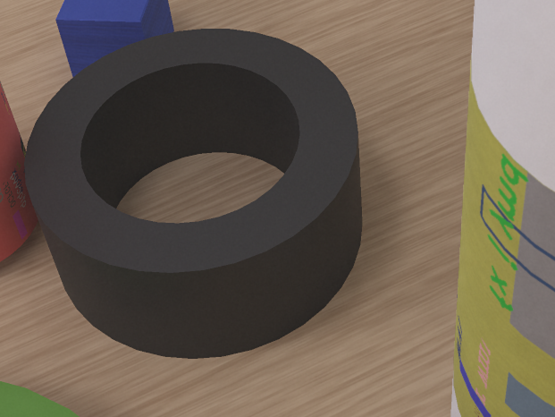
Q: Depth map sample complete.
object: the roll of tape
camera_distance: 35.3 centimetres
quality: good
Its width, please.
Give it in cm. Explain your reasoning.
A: Distance ≈ 35.3 cm (as stated)
Endpoints: (47, 244), (358, 141)
Apparent size = √((358 − 47)² + (244 − 141)²) = 328 px
Focal length ≈ 1060 px
Real size = distance × apparent size / focal length = 35.3 × 328 / 1060 = 10.9 cm
